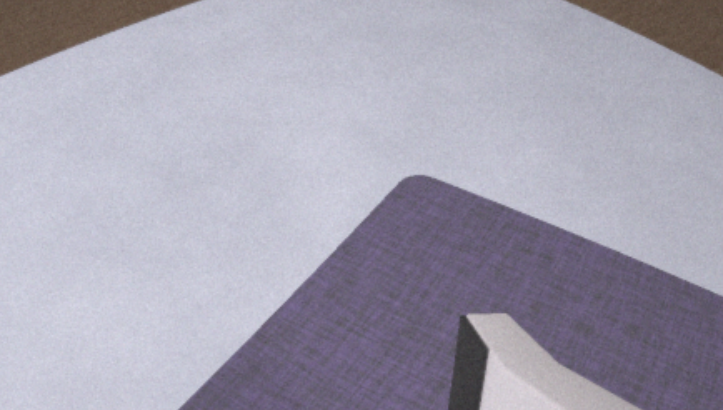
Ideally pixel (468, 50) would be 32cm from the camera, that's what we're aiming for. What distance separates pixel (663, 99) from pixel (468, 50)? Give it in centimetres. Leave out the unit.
15.9
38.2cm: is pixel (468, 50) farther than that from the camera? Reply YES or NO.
YES.
